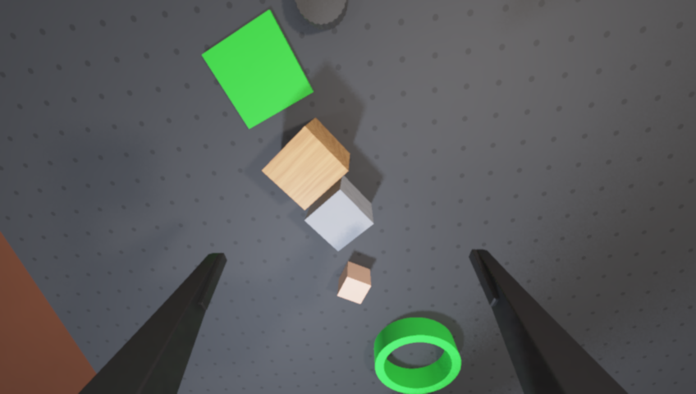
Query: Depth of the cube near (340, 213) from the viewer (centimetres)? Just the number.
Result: 21.9
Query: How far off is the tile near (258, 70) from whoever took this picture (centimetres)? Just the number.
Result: 21.3
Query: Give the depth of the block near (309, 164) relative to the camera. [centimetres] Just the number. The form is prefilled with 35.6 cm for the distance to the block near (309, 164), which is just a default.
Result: 19.1
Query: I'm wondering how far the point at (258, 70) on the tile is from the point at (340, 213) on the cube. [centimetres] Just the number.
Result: 12.9
